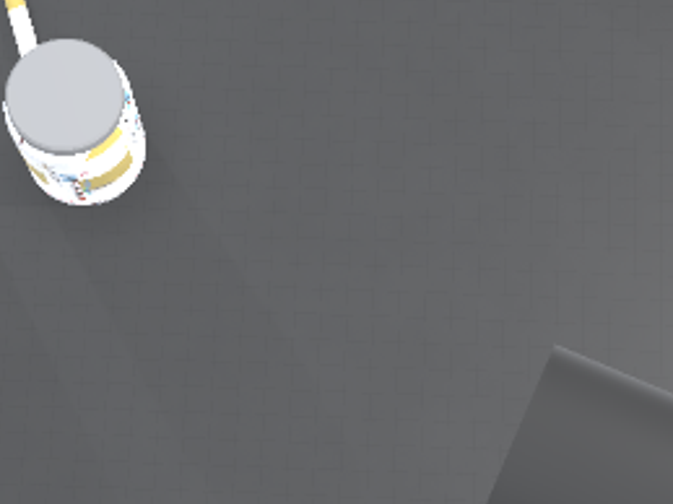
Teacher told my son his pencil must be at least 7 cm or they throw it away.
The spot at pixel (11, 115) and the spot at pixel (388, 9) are 31 cm apart.
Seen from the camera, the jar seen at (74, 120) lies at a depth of 141 cm.
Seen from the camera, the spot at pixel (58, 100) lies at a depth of 142 cm.
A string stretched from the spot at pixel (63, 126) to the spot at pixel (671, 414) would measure 60 cm.
